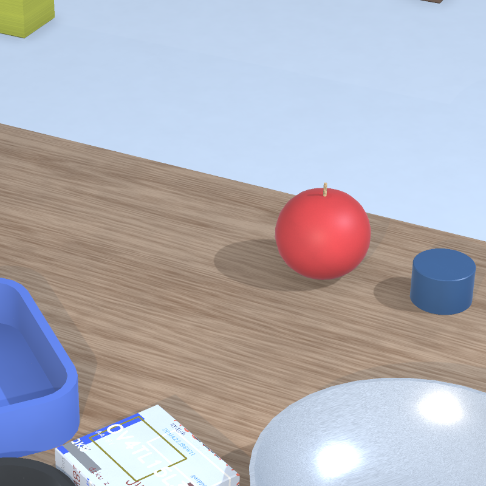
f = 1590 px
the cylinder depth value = 112cm
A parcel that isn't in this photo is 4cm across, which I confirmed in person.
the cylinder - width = 4cm
